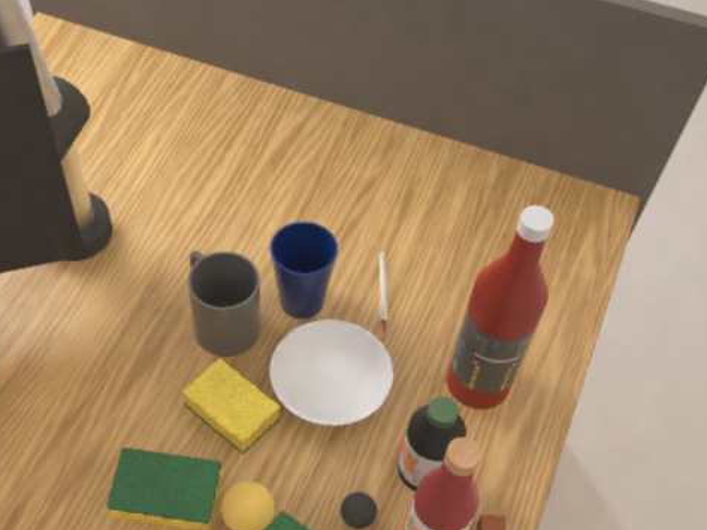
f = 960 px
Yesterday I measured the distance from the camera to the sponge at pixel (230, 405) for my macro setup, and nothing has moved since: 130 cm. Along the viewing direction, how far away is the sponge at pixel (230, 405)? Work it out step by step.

Depth ≈ 130.0 cm (your figure)
No estimate is needed, so the answer is 130.0 cm.
